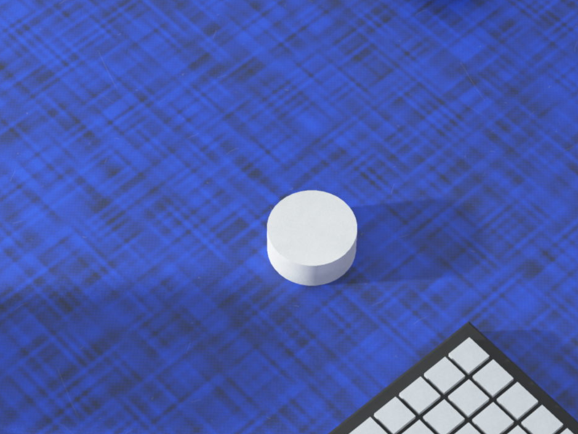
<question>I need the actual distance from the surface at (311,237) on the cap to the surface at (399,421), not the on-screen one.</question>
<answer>Around 4.9 inches</answer>
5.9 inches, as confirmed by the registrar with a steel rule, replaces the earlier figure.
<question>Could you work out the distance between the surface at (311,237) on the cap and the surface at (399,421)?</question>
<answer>5.9 inches</answer>
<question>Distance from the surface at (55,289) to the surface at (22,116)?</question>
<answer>Around 6 inches</answer>
